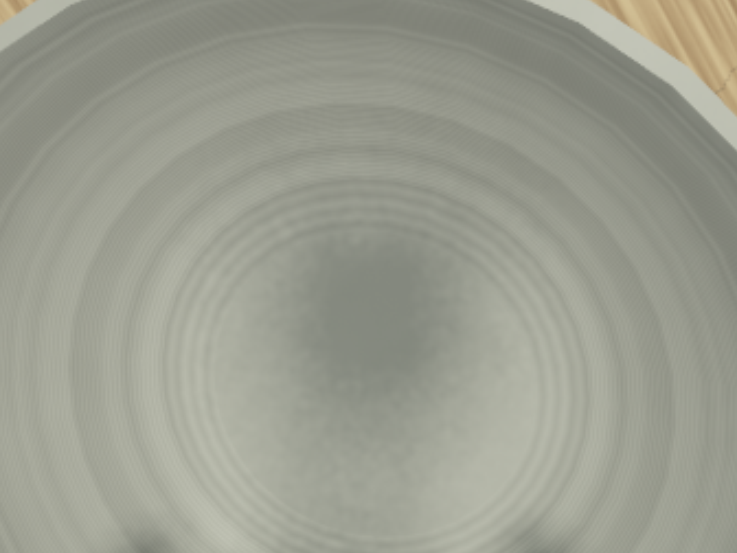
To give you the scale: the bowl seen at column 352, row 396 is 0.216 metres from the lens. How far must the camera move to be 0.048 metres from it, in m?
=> 0.168 metres
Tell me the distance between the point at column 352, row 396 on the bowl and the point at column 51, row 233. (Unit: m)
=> 0.082 metres
